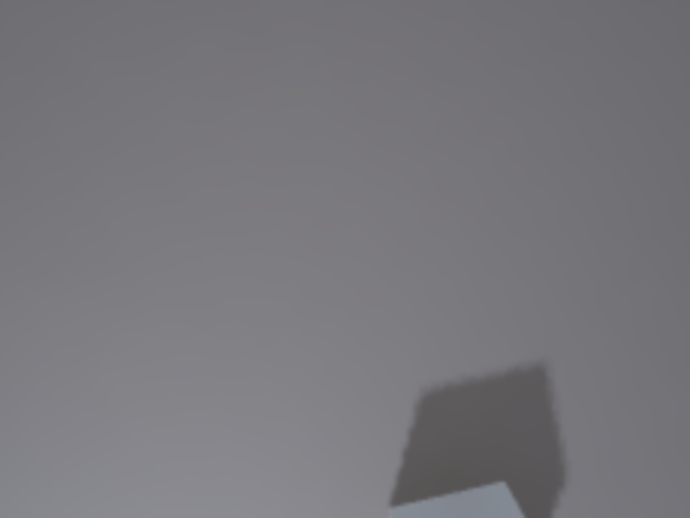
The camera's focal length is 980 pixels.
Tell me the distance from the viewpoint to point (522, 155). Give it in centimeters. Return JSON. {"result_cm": 21}
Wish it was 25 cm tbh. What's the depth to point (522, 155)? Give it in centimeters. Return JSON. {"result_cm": 21}
